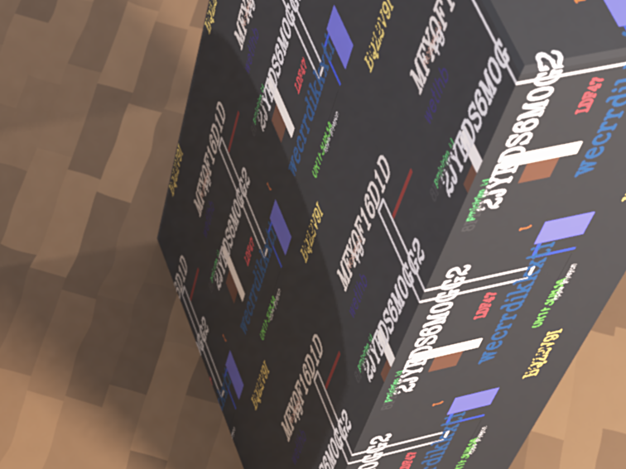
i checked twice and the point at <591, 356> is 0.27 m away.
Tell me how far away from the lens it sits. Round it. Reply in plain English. The answer is 0.27 m.
